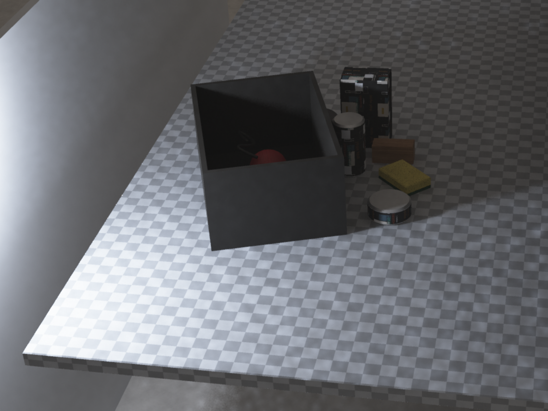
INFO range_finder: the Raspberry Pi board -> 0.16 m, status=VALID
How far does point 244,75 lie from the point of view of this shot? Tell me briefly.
2.81 m or so.
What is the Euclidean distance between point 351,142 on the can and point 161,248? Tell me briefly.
approx 0.45 m
